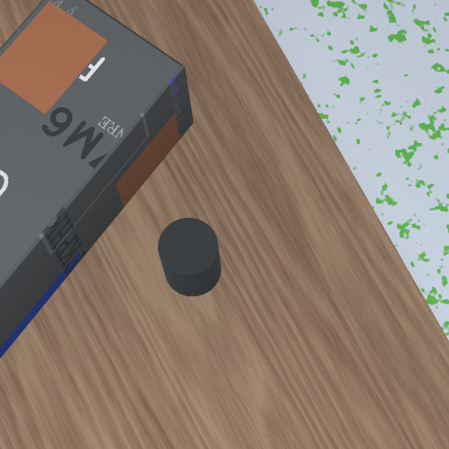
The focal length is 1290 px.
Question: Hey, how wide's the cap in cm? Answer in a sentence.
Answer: Width-wise, the cap comes in at 1.6 centimetres.

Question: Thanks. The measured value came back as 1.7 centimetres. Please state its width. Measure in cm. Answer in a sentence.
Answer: For the cap, the width is 1.7 centimetres.

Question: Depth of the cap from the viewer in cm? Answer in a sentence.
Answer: The depth at the cap is 37.8 centimetres.

